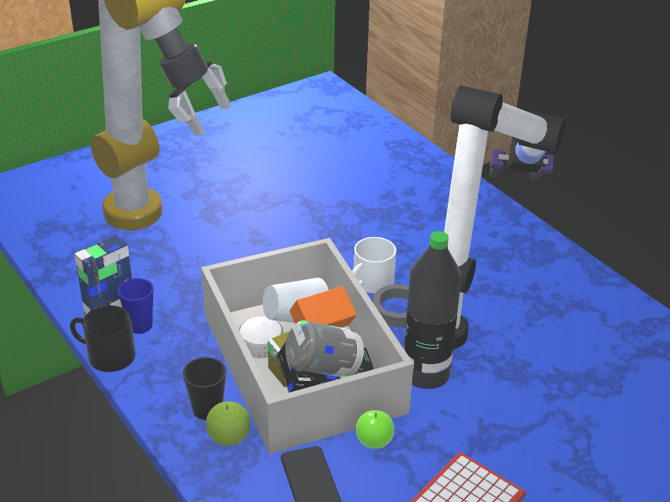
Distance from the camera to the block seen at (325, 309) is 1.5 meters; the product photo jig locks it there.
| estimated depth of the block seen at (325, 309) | 1.5 meters |
